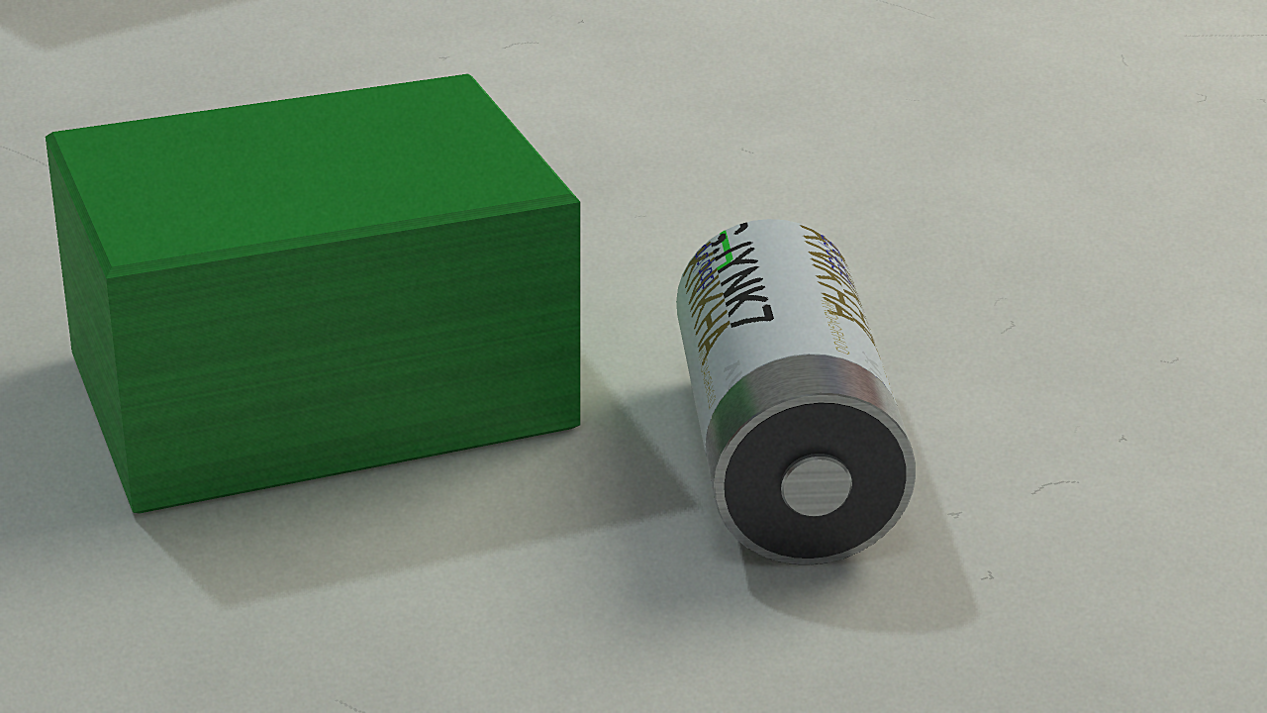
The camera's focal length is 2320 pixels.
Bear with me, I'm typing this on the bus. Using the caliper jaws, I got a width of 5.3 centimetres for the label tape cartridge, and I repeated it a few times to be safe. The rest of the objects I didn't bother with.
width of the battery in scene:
2.5 centimetres
